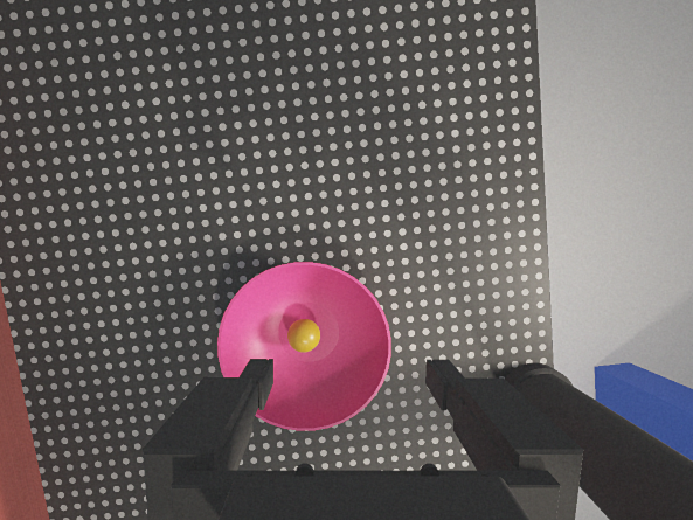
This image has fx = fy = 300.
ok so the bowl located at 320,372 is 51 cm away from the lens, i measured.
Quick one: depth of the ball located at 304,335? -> Around 45.6 cm
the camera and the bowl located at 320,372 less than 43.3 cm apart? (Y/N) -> N
